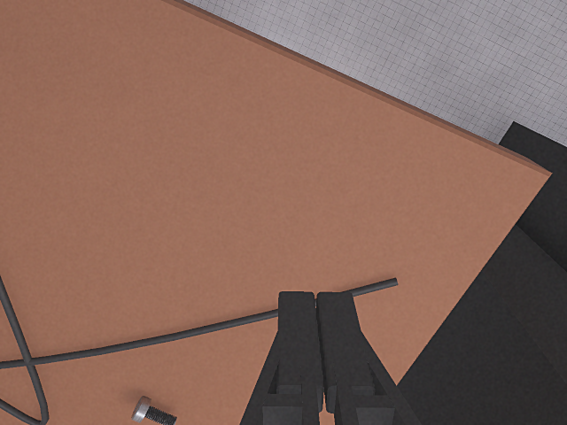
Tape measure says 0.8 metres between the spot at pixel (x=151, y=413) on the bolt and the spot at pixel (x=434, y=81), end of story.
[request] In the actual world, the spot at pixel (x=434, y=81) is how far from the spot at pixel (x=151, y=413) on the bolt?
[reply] 0.8 metres
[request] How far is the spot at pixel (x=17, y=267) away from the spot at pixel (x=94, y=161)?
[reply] 0.083 metres
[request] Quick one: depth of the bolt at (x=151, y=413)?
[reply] 0.277 metres
